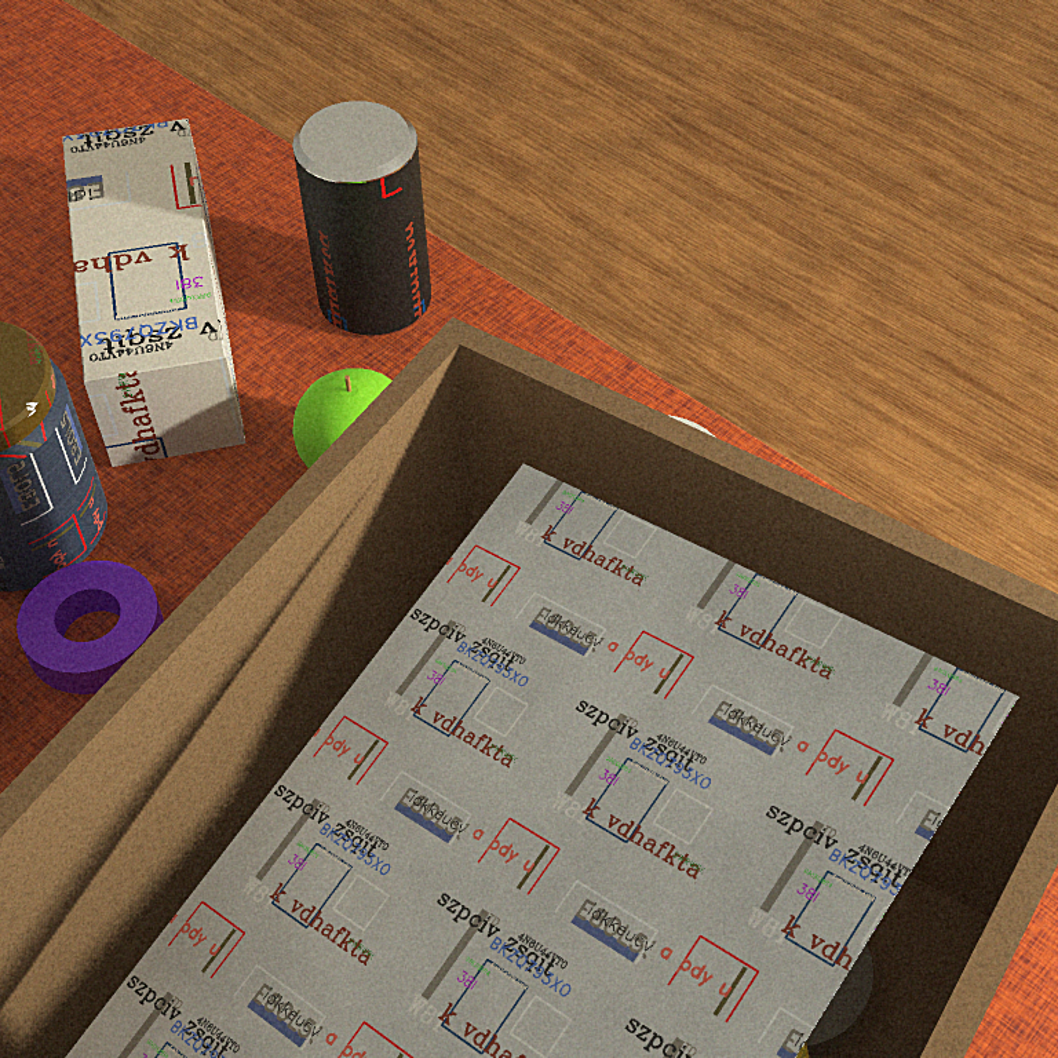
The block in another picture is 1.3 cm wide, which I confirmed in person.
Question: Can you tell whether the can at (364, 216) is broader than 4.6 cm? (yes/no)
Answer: Yes

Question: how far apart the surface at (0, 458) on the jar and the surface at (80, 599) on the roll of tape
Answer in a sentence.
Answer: The distance is about 9.1 cm.

